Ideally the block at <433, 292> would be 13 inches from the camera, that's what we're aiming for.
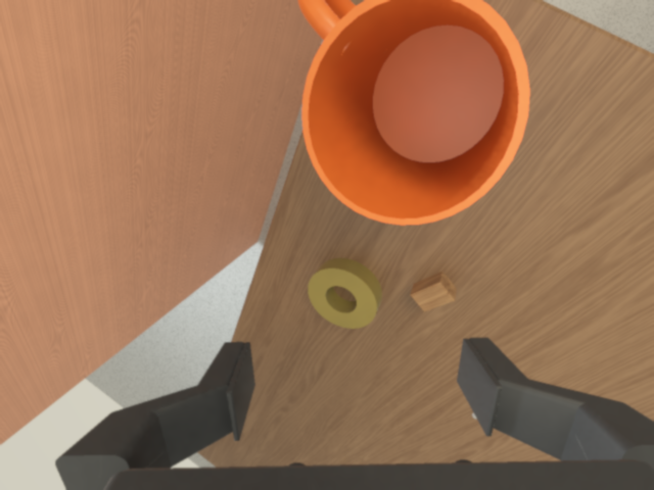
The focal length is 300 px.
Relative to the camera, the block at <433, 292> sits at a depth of 9.6 inches.
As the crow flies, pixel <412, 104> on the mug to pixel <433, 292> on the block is 5.5 inches.
